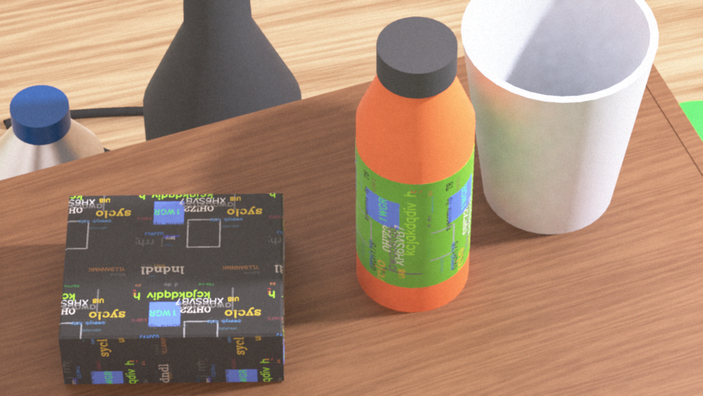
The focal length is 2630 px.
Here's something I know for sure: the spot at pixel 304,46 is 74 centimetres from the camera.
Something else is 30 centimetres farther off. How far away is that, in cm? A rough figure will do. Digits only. 104
